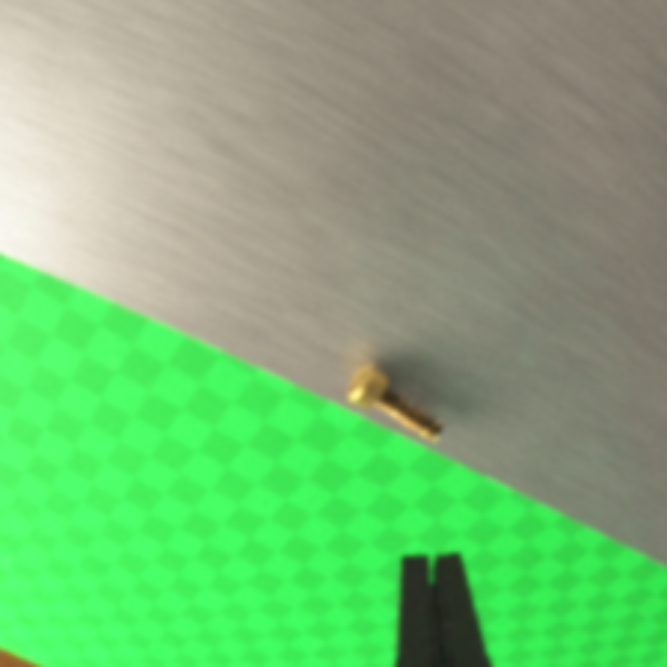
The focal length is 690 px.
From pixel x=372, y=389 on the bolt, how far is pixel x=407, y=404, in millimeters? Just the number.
18

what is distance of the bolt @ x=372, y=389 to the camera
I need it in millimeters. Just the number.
250

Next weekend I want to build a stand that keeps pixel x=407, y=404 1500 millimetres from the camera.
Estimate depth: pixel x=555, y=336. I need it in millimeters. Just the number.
253

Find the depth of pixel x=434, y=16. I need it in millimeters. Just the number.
200

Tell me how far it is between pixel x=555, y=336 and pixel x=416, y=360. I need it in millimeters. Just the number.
54

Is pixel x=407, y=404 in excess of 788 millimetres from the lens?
no

